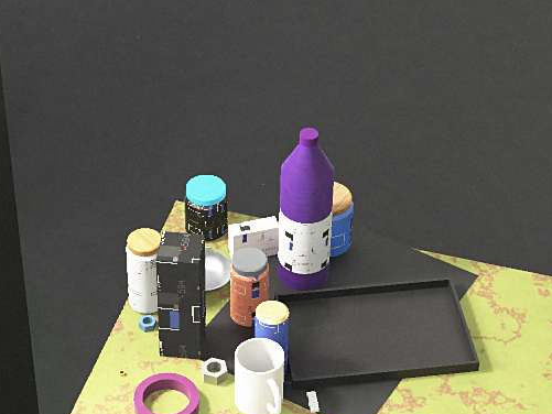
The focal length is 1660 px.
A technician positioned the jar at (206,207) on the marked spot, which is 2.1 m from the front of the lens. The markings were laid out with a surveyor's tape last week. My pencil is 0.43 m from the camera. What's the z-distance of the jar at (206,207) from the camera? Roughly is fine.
2.1 m

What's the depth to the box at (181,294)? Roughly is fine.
around 1.9 m

